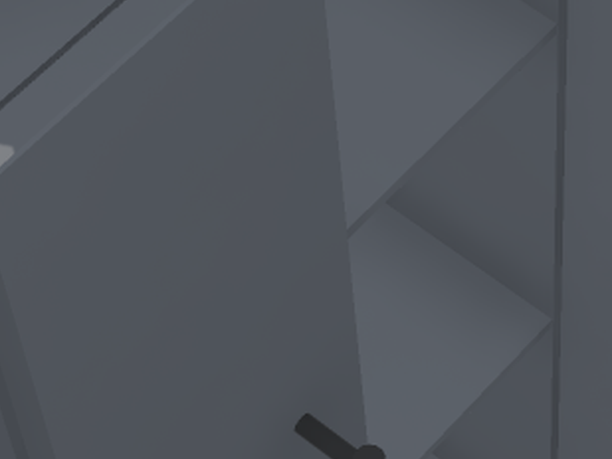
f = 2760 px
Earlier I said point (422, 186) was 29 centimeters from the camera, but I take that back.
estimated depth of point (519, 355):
110 centimeters
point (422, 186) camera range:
110 centimeters
